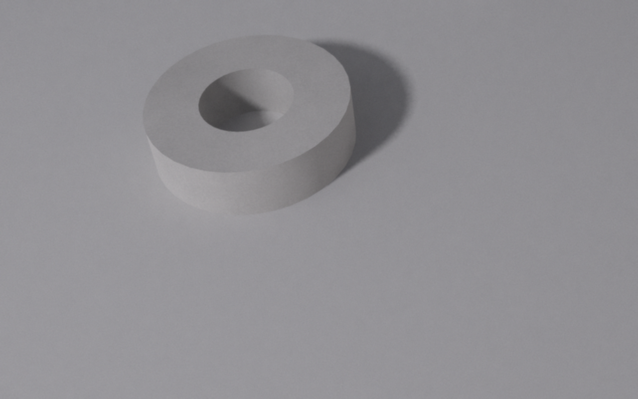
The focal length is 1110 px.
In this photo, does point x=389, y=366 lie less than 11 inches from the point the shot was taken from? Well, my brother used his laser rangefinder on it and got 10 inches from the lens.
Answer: Yep
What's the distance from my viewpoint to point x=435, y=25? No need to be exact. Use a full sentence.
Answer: In camera coordinates, point x=435, y=25 has a depth of 13 inches.
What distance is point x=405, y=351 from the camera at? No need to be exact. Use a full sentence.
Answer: The z-distance from the camera to point x=405, y=351 is 10 inches.
